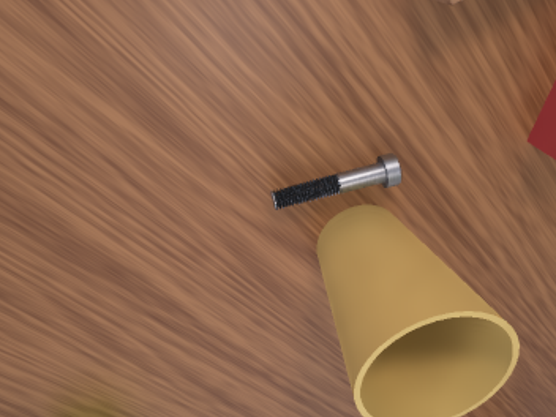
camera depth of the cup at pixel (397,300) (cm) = 22
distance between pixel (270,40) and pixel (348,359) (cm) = 16
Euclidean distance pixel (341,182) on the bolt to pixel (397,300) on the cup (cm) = 8
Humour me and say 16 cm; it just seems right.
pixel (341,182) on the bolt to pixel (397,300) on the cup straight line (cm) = 8
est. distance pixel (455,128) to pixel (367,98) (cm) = 6
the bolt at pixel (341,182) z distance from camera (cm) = 28
